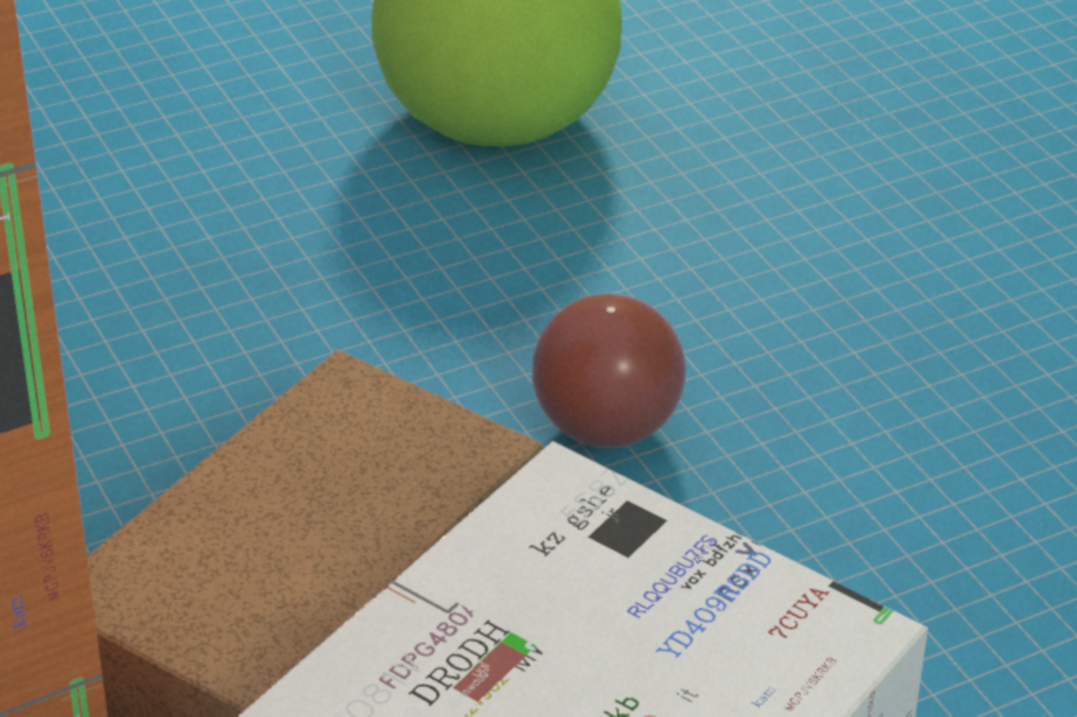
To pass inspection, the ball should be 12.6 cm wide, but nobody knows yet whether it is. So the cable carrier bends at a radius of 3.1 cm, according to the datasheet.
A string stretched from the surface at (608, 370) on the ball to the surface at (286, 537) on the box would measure 9.8 cm.
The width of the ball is 3.9 cm.
